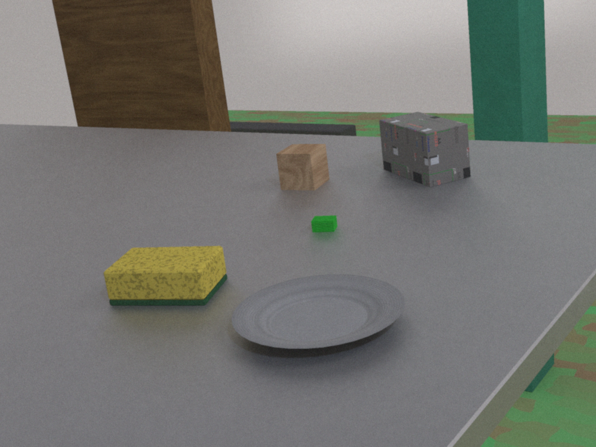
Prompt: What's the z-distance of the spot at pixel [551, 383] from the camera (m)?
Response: 2.427 m

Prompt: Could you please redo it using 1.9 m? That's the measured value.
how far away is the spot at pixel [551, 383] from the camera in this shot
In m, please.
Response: 1.9 m

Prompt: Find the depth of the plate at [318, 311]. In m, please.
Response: 0.619 m

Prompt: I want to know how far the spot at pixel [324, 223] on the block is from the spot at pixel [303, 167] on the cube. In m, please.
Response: 0.145 m

